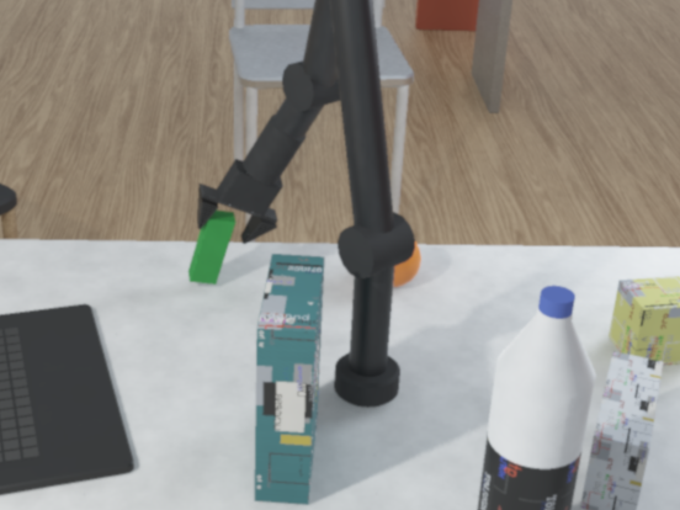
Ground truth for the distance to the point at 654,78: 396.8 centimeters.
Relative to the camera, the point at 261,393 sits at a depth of 105.8 centimeters.
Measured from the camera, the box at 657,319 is 132.5 centimeters away.
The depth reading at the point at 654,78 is 396.8 centimeters.
